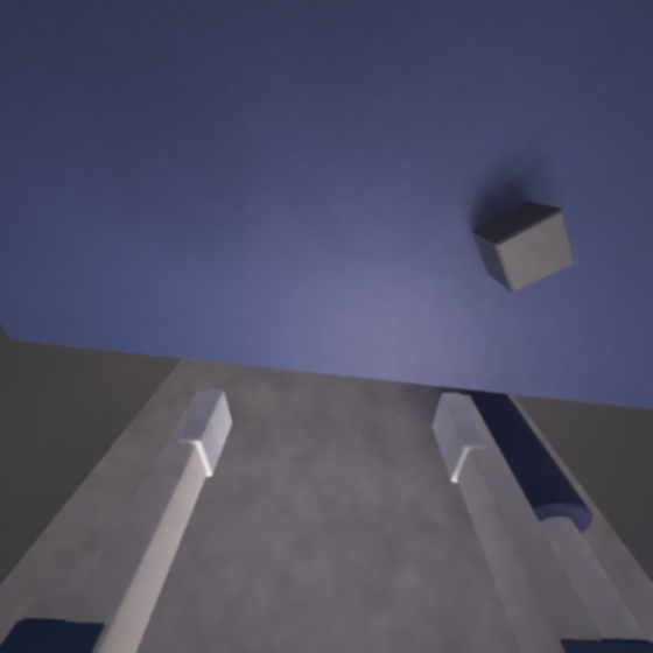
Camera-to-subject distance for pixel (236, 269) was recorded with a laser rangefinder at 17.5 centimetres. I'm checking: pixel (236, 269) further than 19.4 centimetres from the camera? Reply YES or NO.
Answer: NO
